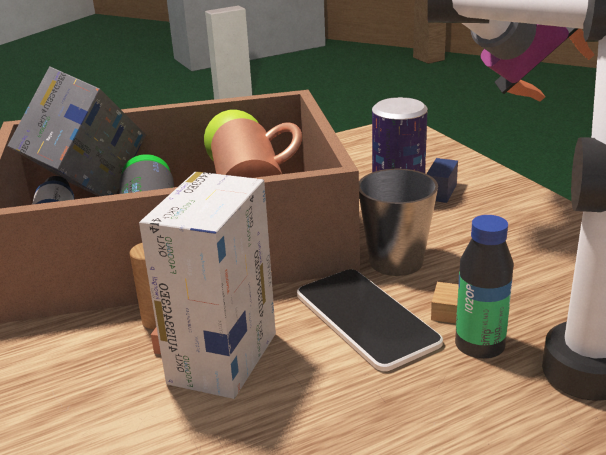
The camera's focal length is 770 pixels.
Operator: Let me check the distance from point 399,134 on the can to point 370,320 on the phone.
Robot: 0.264 m
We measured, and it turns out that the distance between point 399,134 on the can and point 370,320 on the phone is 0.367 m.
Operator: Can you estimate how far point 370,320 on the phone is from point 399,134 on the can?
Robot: 0.367 m
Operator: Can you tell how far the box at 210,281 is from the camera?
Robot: 0.844 m
